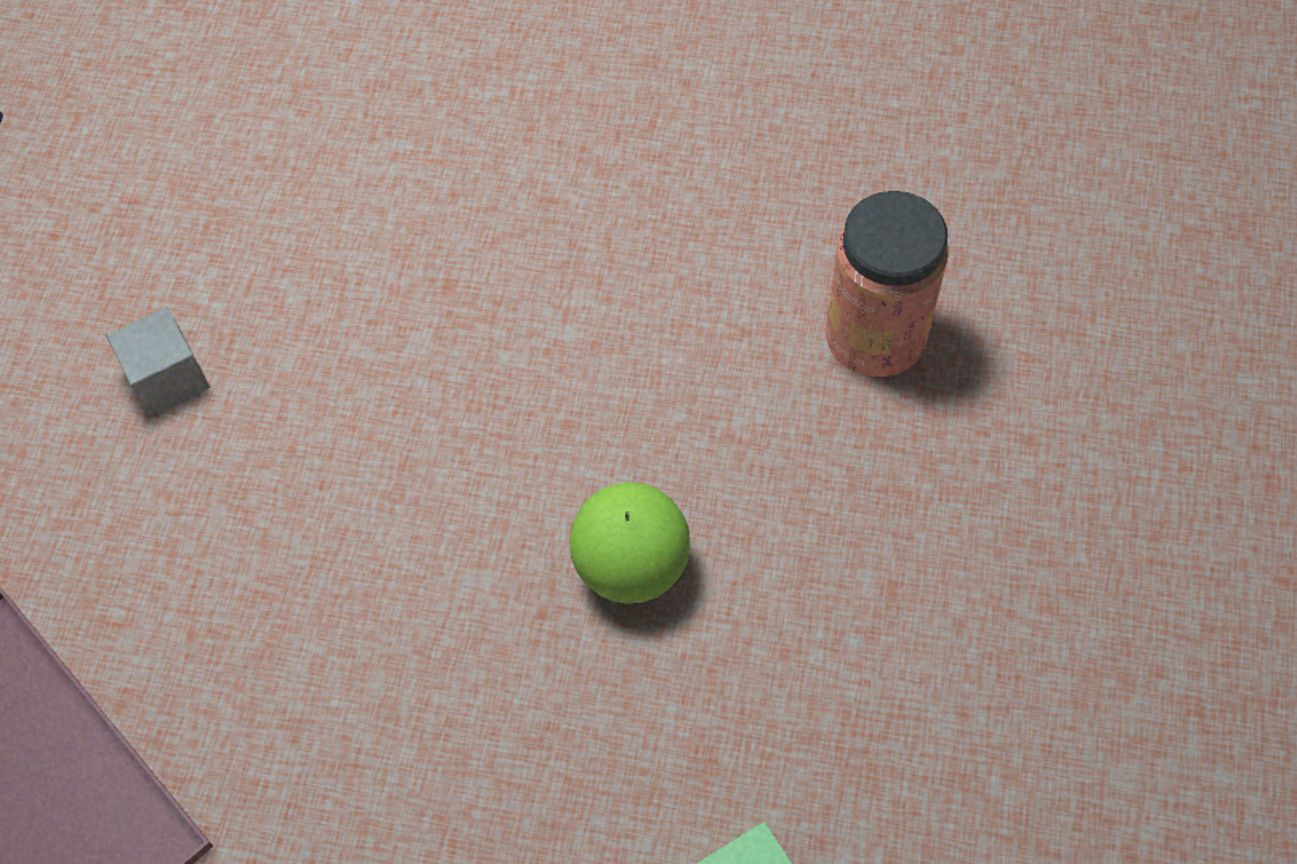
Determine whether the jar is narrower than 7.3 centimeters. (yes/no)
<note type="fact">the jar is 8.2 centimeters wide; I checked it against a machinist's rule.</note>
no
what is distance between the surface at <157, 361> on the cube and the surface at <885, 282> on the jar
I get 59.8 centimeters.
